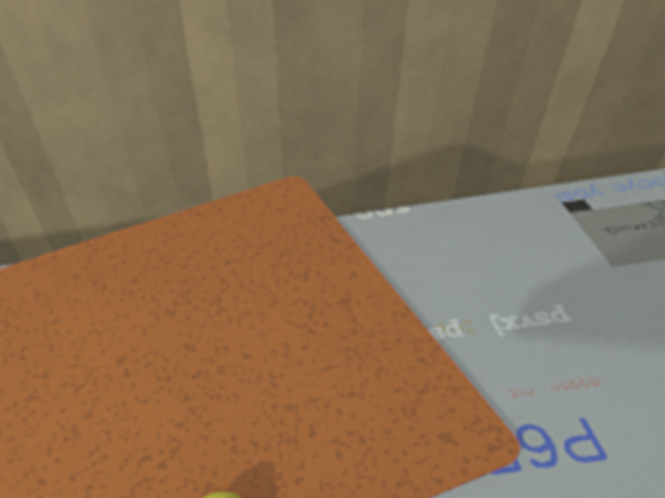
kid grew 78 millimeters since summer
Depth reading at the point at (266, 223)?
Approximately 331 millimeters.
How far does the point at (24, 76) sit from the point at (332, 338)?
Estimated: 451 millimeters.
